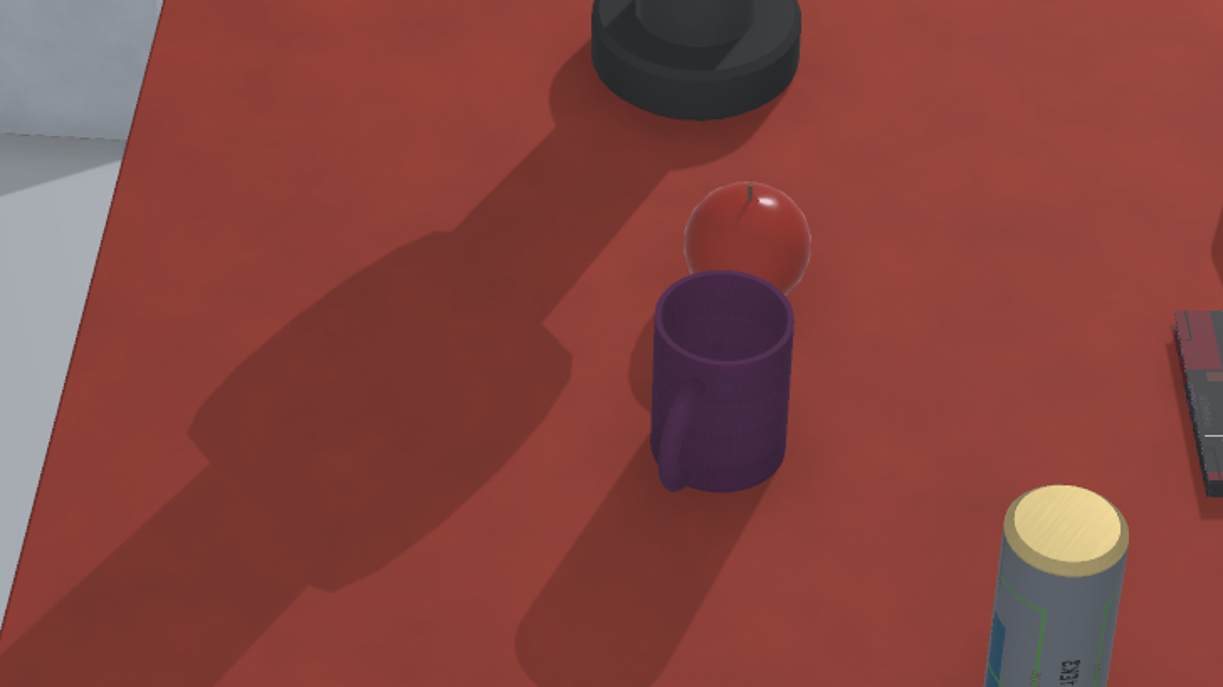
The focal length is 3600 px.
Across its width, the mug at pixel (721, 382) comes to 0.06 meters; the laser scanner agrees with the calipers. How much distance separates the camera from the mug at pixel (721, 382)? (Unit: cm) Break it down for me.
Physical span: about 6.0 cm (given)
Opposite edges: (652, 379), (788, 384)
Span in pixels = sqrt((788 - 652)^2 + (384 - 379)^2) = 136 px
Distance from the camera = focal length * physical span / span in pixels = 3600 * 6.0 / 136 = 158.8 cm
